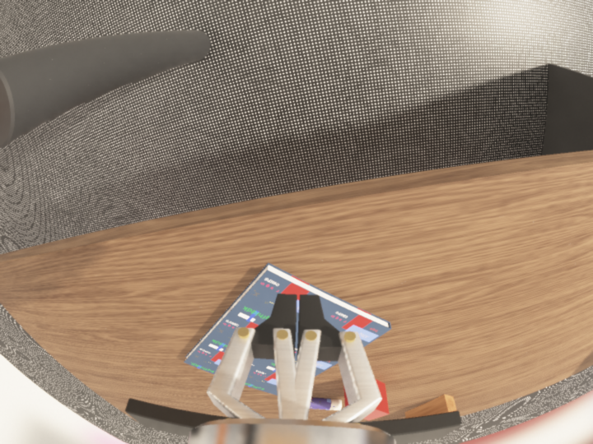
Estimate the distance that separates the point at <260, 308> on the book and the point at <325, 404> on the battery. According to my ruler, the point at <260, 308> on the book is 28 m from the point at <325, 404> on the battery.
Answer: I think there's been a mix-up: it looks like 27.7 cm, not 28 m.
